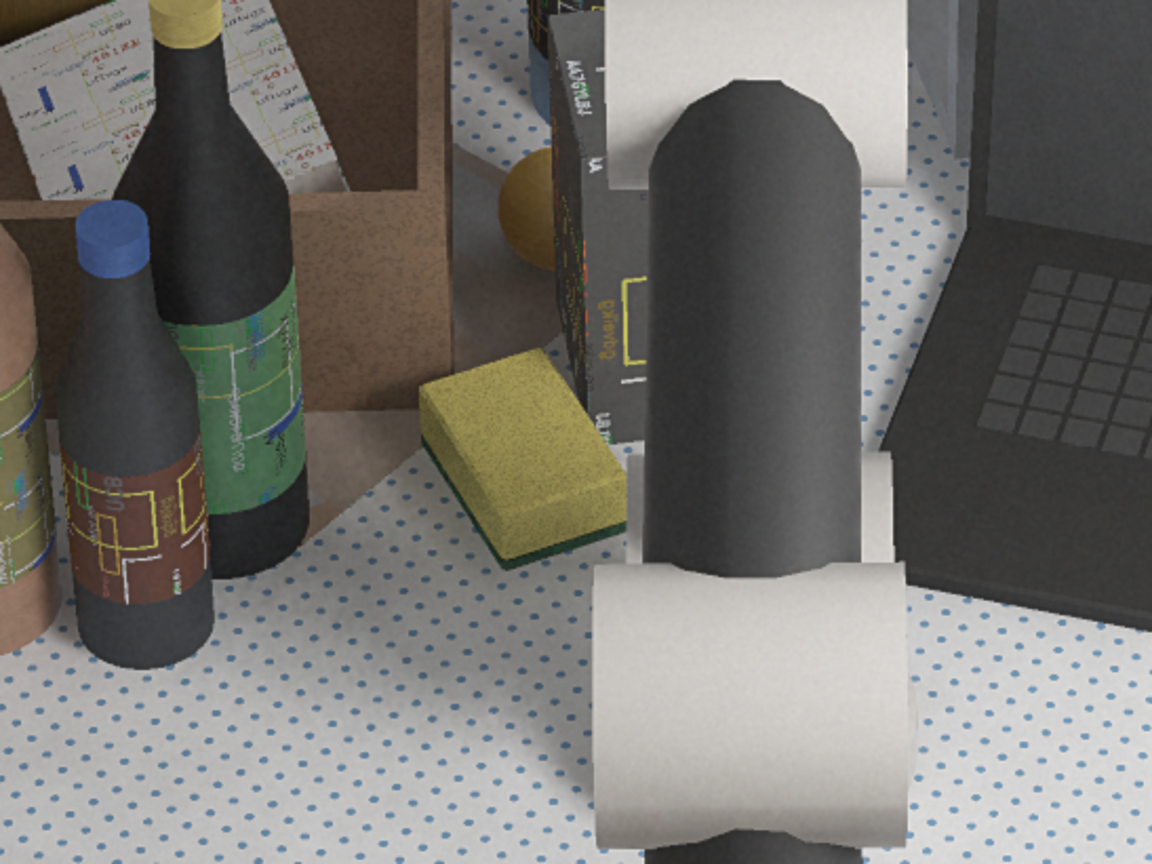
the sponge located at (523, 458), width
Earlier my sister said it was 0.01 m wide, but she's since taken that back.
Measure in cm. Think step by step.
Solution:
Depth: about 327.4 cm
Opposite edges: (457, 500), (587, 417)
Size in the image = sqrt((587 - 457)^2 + (500 - 417)^2) = 154 px
Focal length: about 7450 px
True size = depth * size in the image / focal length = 327.4 * 154 / 7450 = 6.8 cm
